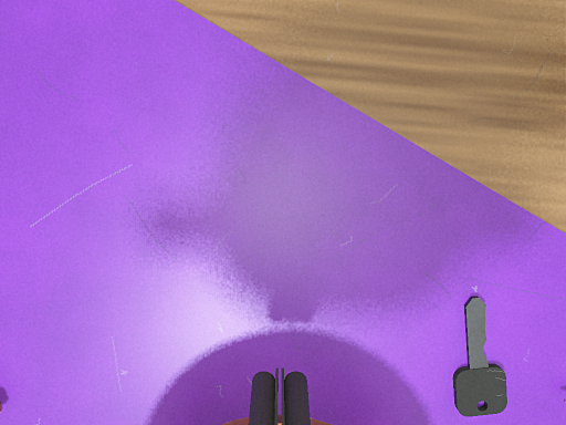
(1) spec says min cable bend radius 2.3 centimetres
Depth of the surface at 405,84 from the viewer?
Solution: Measured from the camera, the surface at 405,84 is 16.7 centimetres away.
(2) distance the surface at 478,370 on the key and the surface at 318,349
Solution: From the surface at 478,370 on the key to the surface at 318,349 it is 5.8 centimetres.
